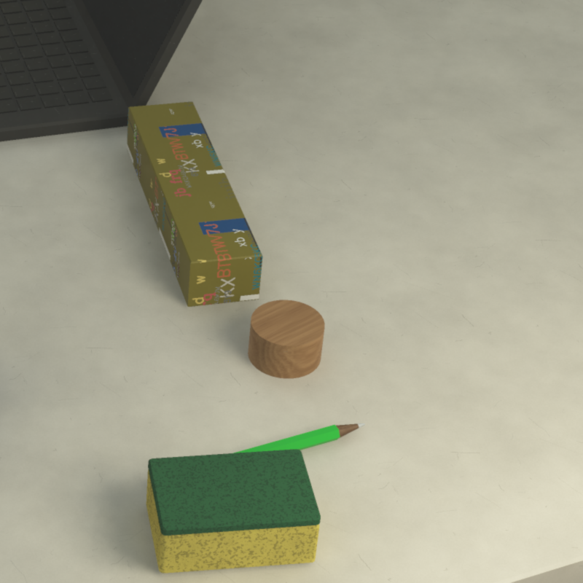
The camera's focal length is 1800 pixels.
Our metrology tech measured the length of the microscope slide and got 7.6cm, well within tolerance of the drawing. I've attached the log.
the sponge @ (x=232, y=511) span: 9.5cm.
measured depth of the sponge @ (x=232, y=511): 100.9cm.
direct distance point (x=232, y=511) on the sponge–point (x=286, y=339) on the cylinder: 17.2cm.
